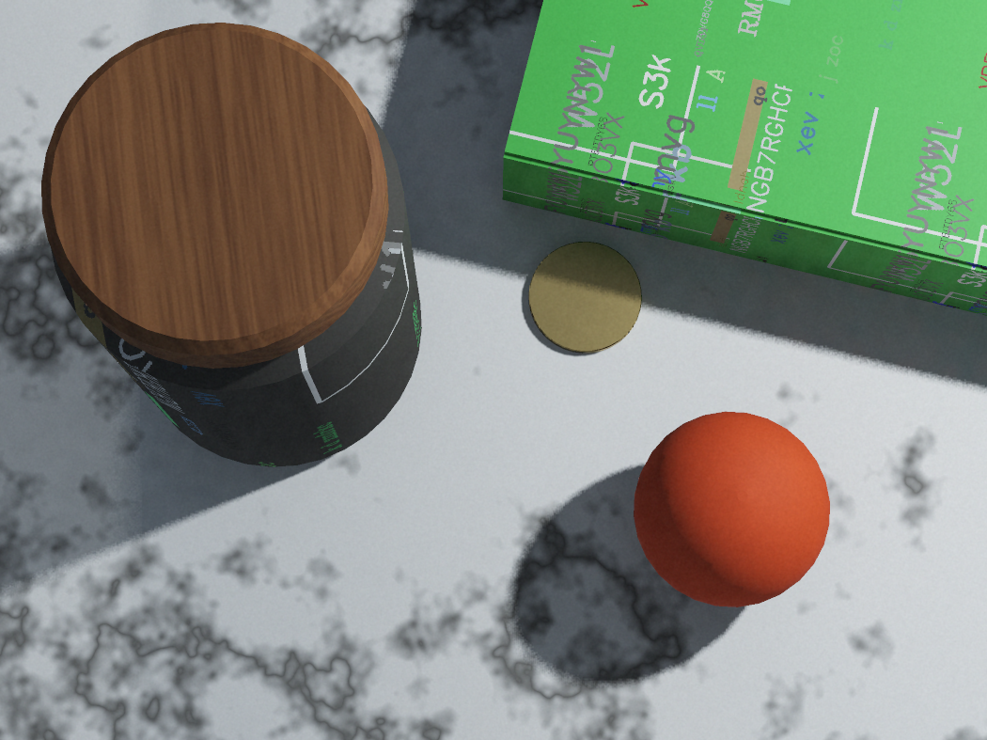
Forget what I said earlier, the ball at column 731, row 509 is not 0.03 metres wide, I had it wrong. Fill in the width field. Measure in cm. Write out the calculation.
Depth ≈ 42.5 cm
Edges: (646, 463), (817, 555)
Size in the image = √((817 - 646)² + (555 - 463)²) = 194 px
Focal length ≈ 2120 px
Real size = depth · size in the image / focal length = 42.5 · 194 / 2120 = 3.9 cm
